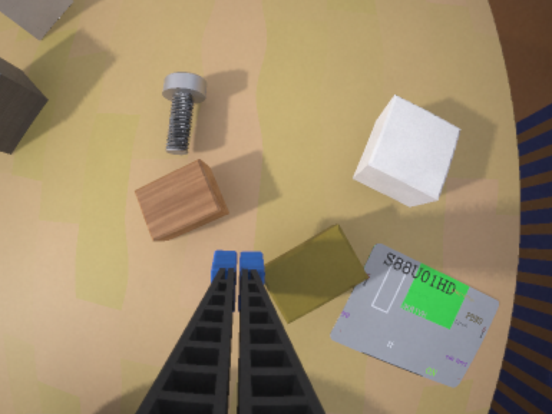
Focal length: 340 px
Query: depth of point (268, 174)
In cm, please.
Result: 17
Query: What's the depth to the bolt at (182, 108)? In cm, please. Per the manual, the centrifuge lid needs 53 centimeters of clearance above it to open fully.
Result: 16
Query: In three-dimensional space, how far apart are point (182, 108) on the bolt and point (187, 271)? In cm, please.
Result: 8
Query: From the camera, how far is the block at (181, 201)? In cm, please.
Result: 15
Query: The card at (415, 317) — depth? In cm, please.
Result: 16
